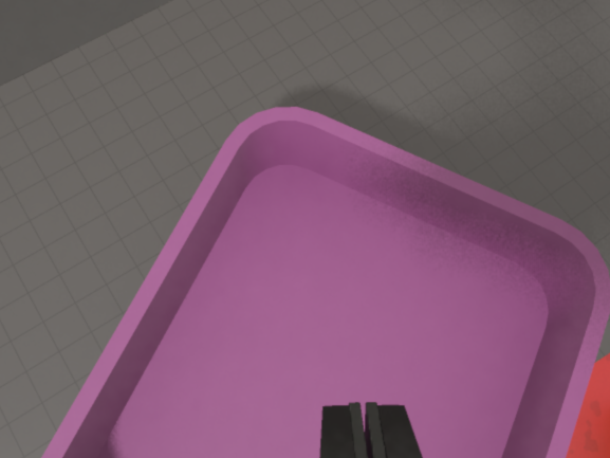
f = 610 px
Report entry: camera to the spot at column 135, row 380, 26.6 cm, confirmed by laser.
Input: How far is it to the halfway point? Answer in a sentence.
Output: Going by the figure you gave, it's 13.3 cm.
